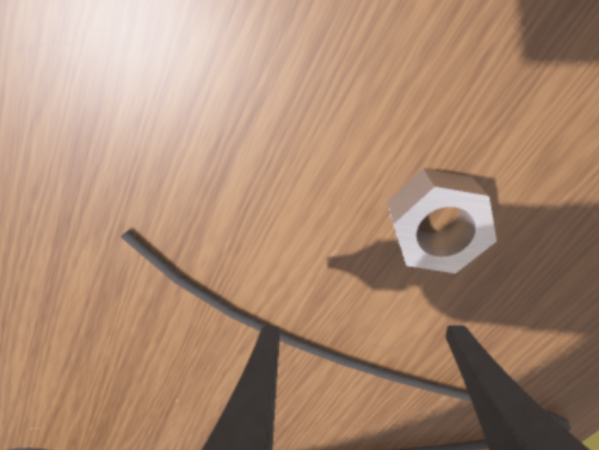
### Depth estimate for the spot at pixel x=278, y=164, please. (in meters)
0.169 m

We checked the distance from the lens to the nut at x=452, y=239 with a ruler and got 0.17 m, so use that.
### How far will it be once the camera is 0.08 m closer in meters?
0.09 m

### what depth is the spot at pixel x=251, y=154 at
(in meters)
0.166 m

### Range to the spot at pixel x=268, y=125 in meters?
0.159 m

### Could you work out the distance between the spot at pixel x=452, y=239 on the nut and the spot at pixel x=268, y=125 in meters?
0.095 m

